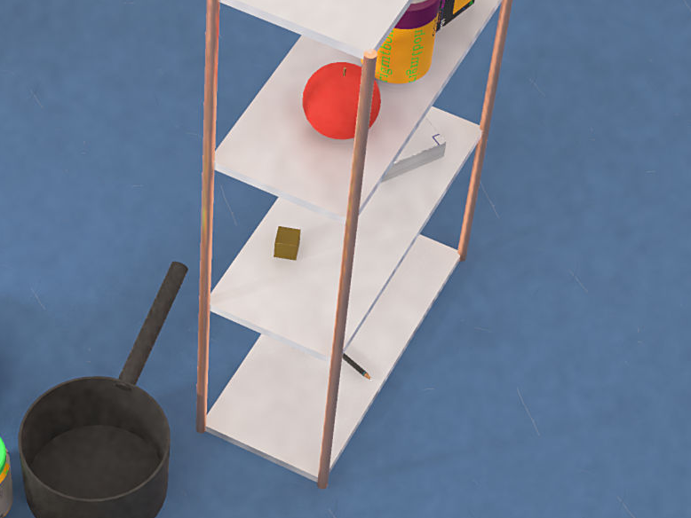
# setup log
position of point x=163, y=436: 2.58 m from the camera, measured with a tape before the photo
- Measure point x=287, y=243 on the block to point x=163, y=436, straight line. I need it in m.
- 0.3 m
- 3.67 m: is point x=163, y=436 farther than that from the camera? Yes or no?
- no
